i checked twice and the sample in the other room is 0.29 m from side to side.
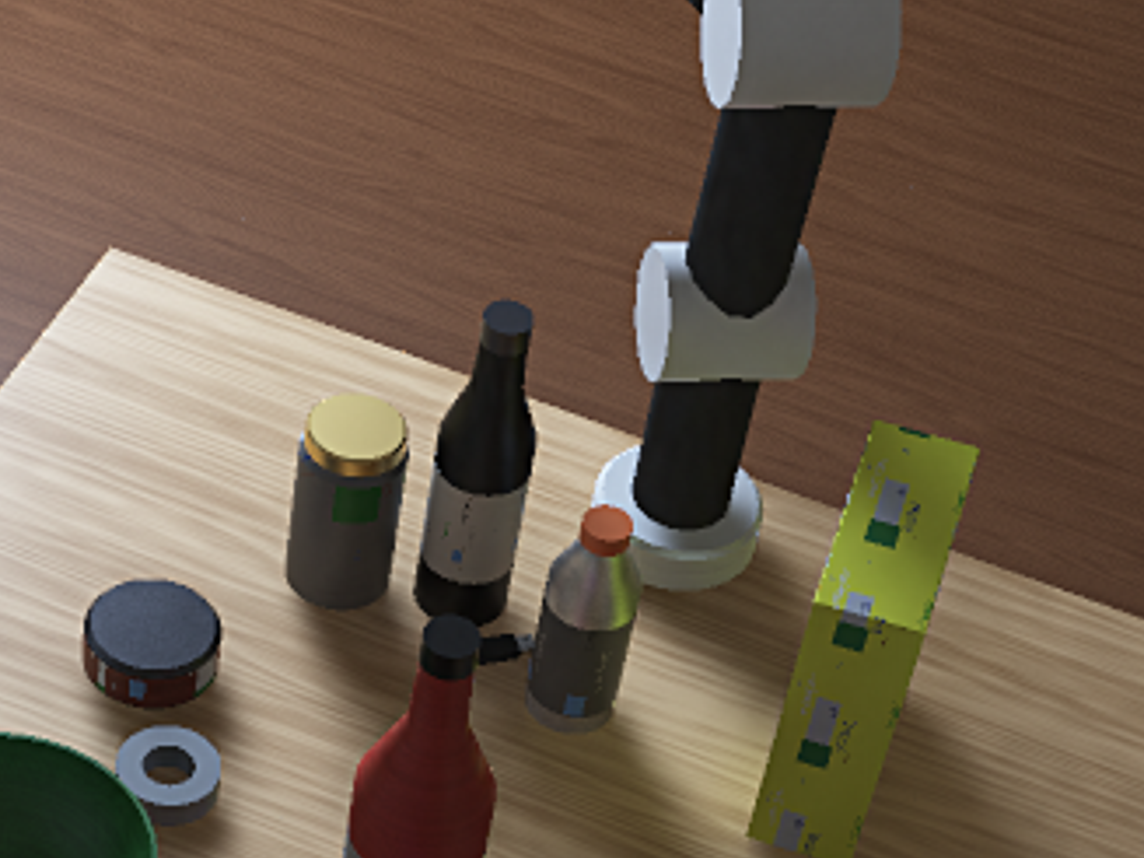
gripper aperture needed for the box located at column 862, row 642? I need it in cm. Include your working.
Distance ≈ 186.7 cm
Edge pixels: (810, 626), (913, 658)
Apparent size = √((913 - 810)² + (658 - 626)²) = 108 px
Focal length ≈ 3350 px
Physical size = distance × apparent size / focal length = 186.7 × 108 / 3350 = 6.0 cm
